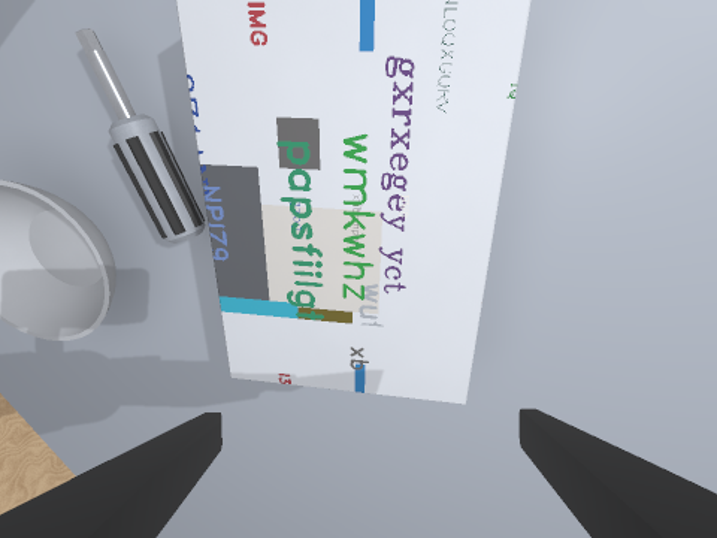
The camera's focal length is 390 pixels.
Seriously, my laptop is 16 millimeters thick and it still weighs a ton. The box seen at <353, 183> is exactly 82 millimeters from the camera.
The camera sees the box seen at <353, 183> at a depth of 82 millimeters.
